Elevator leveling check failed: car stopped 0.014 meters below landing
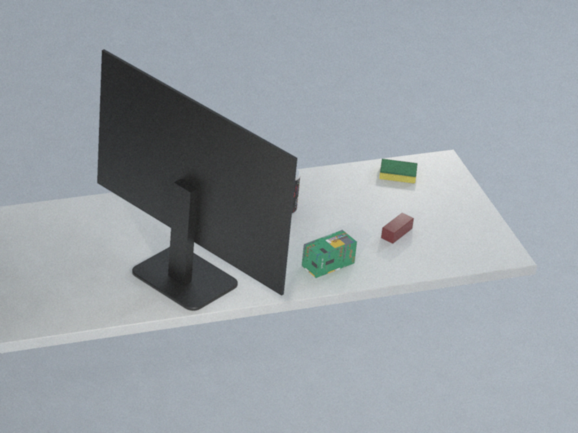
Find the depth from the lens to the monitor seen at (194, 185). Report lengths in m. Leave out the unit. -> 4.91
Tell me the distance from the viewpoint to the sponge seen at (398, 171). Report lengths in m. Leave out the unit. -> 5.5
